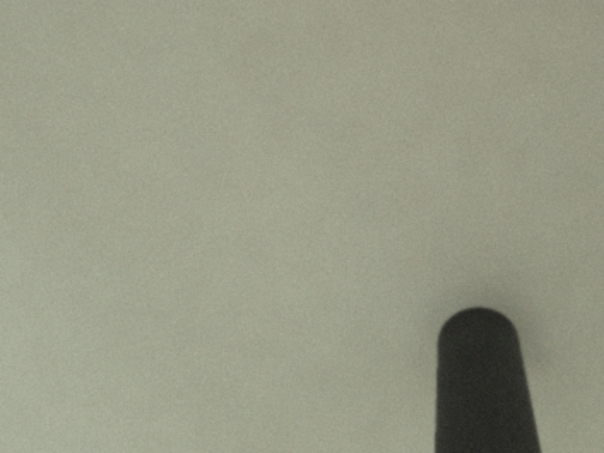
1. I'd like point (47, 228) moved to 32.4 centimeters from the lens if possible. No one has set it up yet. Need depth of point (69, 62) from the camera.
78.8 centimeters from the camera.
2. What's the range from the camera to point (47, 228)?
Depth: 85 centimeters.
